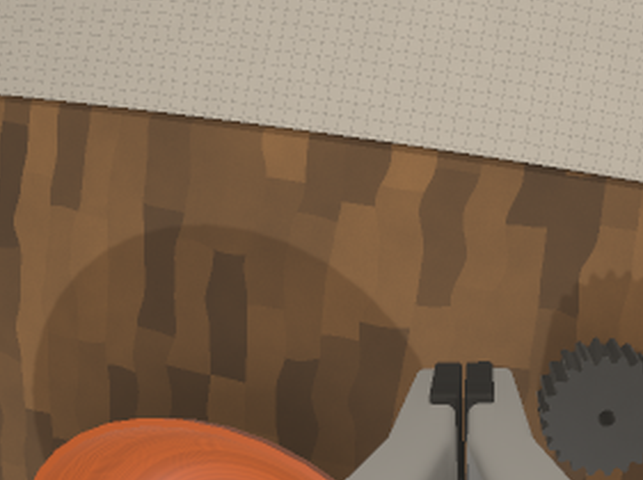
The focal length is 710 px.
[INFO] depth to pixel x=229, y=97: 114.6 centimetres
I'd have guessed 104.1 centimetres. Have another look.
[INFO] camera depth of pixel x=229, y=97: 114.6 centimetres
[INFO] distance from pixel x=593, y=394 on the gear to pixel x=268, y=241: 13.1 centimetres
